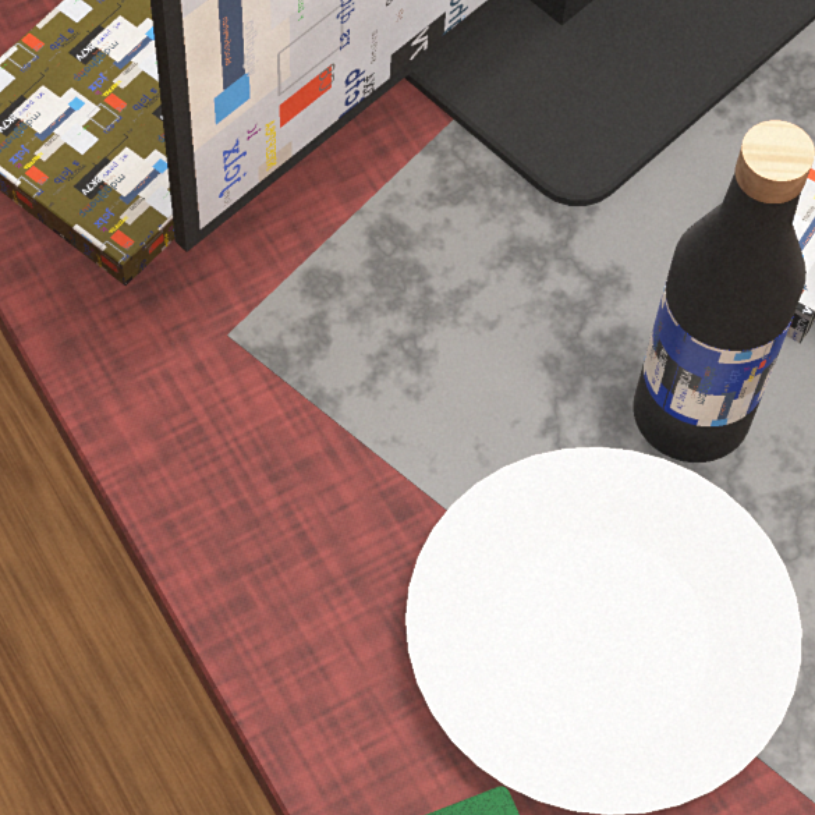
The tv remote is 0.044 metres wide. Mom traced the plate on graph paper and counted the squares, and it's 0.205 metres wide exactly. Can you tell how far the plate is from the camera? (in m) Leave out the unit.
1.181
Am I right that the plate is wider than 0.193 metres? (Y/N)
Y.
